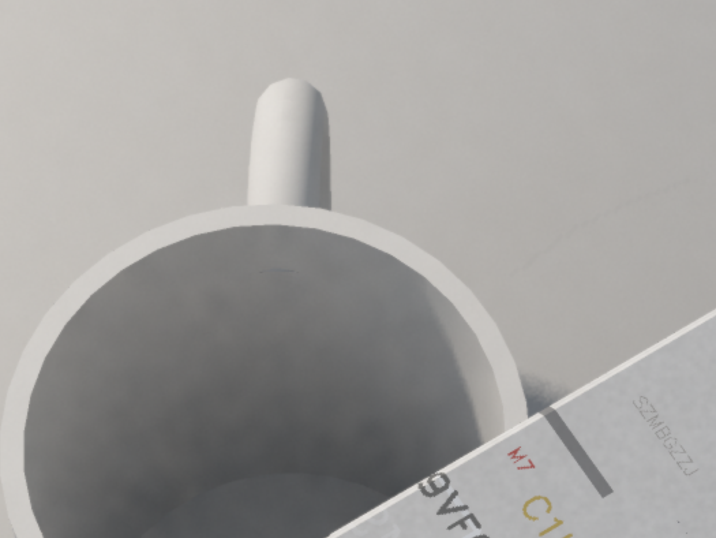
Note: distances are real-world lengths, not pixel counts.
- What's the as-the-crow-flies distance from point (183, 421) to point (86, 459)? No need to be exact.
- 2 centimeters
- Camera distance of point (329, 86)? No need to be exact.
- 49 centimeters
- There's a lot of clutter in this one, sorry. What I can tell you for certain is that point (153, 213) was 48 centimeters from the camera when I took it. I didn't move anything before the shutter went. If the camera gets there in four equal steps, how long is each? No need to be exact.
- 12 centimeters
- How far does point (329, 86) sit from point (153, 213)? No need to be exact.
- 4 centimeters
